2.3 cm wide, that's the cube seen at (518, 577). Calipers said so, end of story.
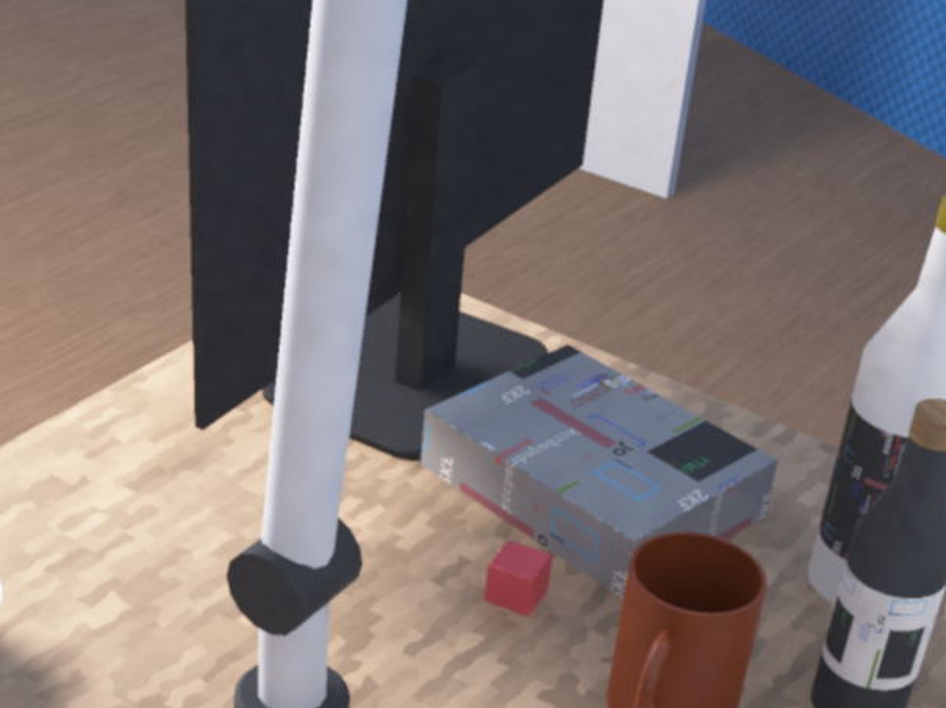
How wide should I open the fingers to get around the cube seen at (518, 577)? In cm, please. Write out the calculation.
Physical size ≈ 2.3 cm, as given
So the width is 2.3 cm.
